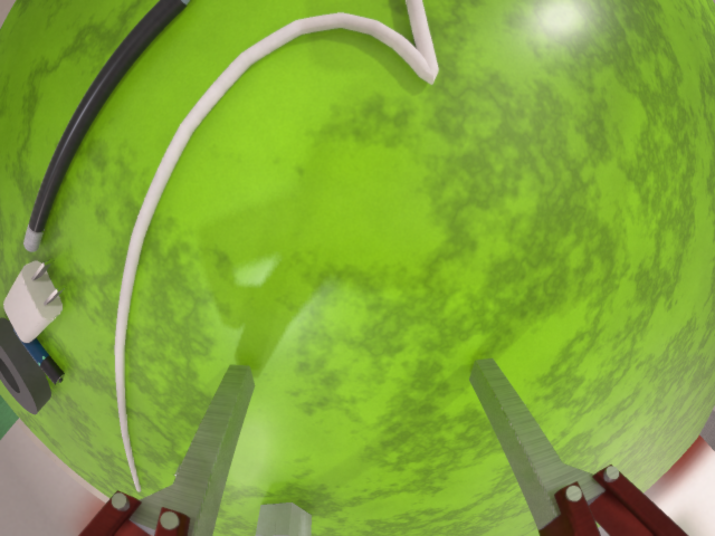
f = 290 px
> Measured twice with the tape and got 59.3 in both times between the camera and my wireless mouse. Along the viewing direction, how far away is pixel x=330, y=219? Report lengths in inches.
3.2 in
